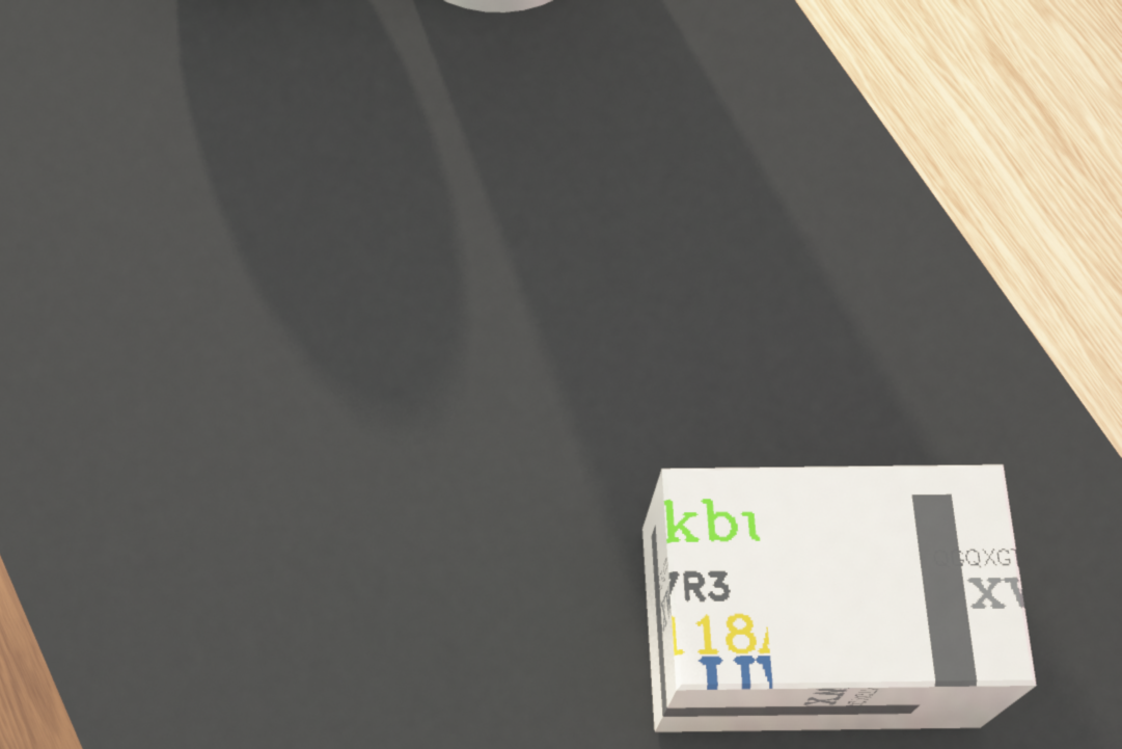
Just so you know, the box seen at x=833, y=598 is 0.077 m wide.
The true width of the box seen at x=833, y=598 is 0.077 m.
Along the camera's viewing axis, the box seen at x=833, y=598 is 0.339 m out.
